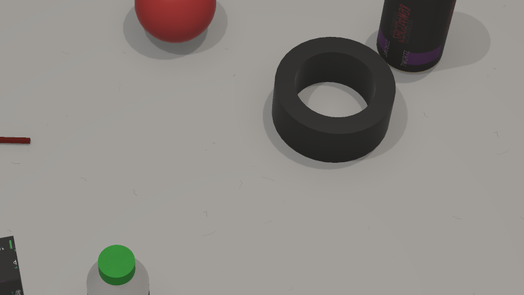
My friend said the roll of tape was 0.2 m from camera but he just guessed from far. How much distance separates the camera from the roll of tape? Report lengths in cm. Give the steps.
True size ≈ 11.1 cm
Edges: (274, 87), (391, 112)
Size in pixels = sqrt((391 - 274)^2 + (112 - 87)^2) = 120 px
Focal length ≈ 1360 px
Distance from the camera = focal length * true size / size in pixels = 1360 * 11.1 / 120 = 125.8 cm
